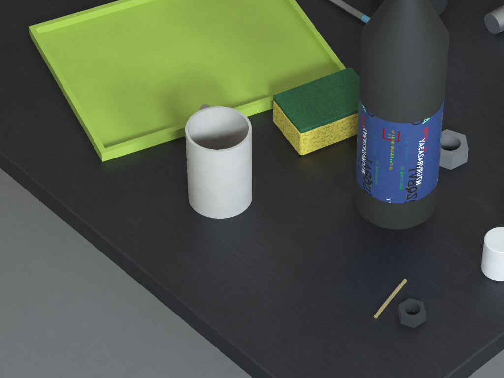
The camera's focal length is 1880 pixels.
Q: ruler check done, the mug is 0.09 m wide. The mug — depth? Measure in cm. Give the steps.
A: Real span ≈ 9.0 cm (as stated)
Opposite edges: (186, 161), (251, 160)
Span in pixels = √((251 - 186)² + (161 - 160)²) = 65 px
Depth = focal length · real span / span in pixels = 1880 · 9.0 / 65 = 260.3 cm
